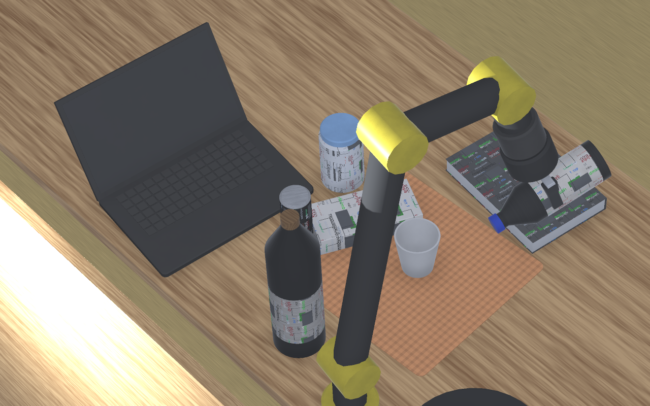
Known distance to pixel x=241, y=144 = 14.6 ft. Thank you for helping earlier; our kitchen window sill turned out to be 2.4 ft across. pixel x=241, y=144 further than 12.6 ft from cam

yes

